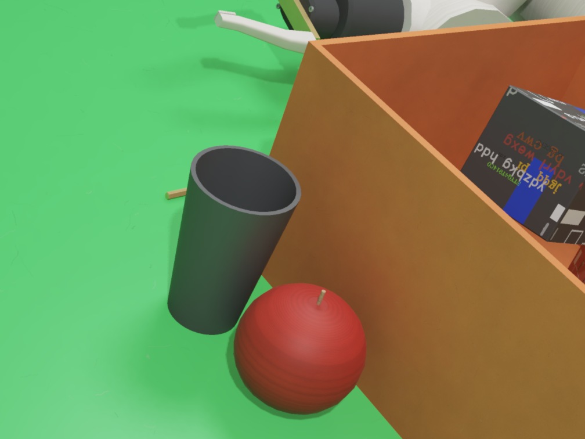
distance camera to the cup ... 66 cm.
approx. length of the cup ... 12 cm.
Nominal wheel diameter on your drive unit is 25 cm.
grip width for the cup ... 6 cm.
